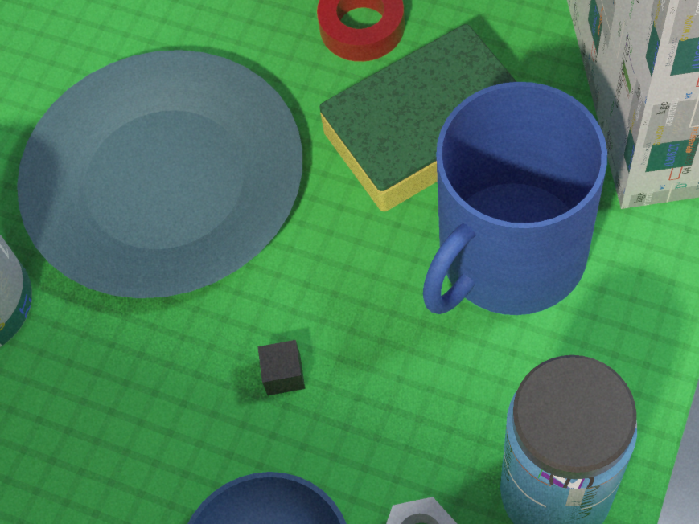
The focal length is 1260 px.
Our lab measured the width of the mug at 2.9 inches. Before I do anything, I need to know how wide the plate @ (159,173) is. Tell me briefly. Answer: 6 inches wide.
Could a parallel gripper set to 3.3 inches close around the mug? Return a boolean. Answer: true
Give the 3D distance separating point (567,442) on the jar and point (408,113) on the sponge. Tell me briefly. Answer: Straight line: 9.4 inches.
